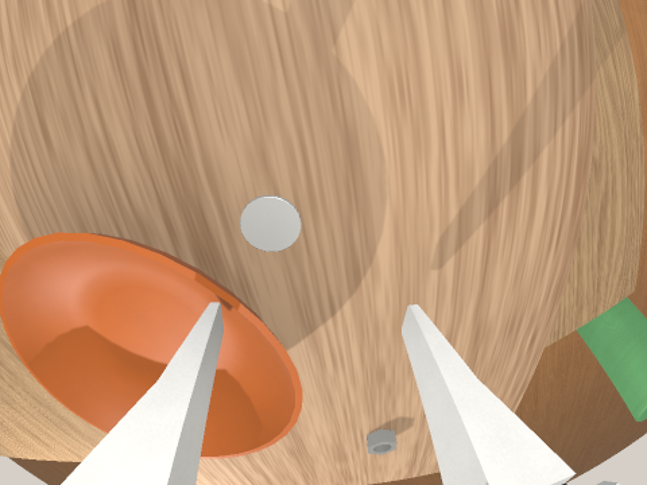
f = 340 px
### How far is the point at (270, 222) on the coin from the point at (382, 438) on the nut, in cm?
Approximately 16.4 centimeters.

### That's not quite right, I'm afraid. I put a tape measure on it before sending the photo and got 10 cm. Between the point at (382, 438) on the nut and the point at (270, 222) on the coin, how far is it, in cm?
10 centimeters

